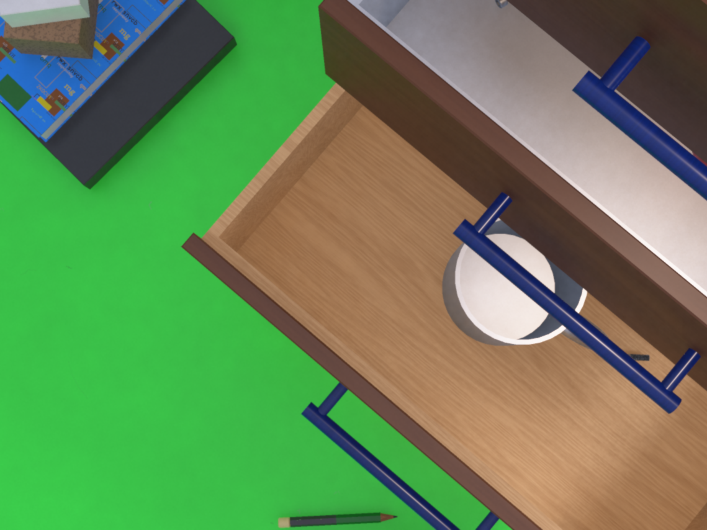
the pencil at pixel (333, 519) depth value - 89 cm.
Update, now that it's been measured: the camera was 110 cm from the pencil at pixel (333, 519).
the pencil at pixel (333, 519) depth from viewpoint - 110 cm.
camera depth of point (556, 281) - 93 cm.
